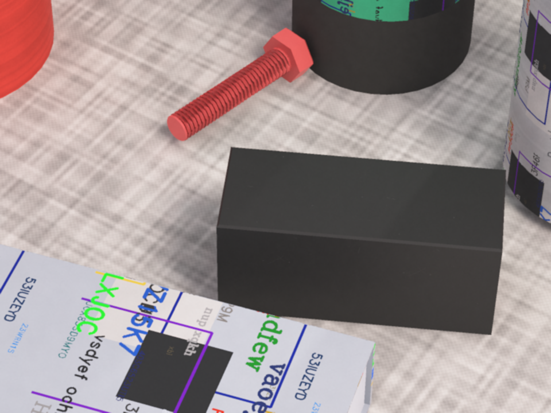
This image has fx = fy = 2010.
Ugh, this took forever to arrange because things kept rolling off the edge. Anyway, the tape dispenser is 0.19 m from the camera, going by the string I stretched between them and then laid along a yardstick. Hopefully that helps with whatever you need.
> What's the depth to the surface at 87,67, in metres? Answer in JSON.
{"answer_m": 0.837}
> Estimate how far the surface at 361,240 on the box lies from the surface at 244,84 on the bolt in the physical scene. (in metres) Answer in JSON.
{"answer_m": 0.126}
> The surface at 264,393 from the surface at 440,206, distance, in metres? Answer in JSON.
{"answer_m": 0.099}
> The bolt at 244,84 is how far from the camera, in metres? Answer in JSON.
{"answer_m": 0.81}
